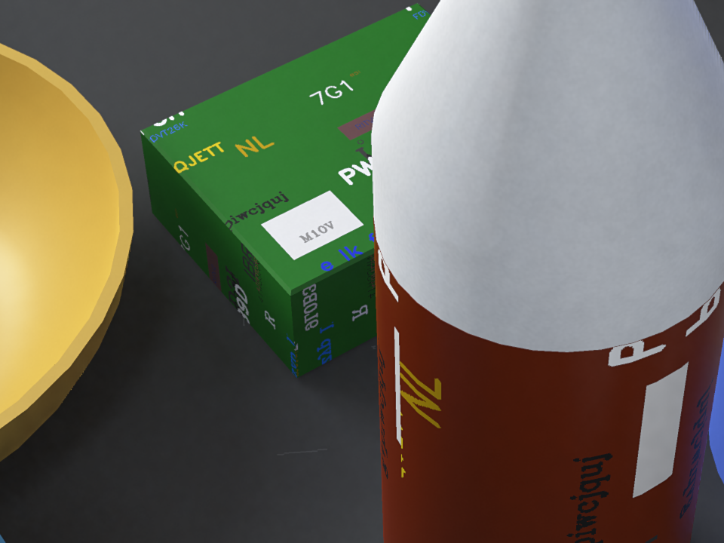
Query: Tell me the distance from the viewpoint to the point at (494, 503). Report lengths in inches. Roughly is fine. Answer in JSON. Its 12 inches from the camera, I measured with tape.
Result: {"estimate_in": 12}
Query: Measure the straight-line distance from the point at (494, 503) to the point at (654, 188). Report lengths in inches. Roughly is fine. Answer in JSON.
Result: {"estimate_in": 3}
